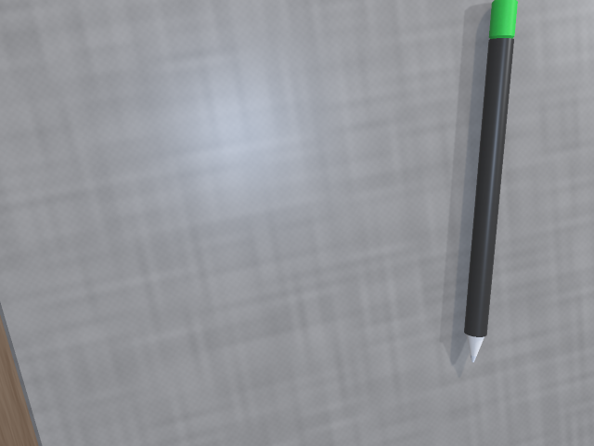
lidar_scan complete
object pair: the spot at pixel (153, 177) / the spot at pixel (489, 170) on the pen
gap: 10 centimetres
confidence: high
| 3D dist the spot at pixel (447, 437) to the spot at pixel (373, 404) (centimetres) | 3 |
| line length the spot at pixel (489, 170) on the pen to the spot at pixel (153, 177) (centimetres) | 10 |
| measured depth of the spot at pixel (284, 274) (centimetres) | 17 |
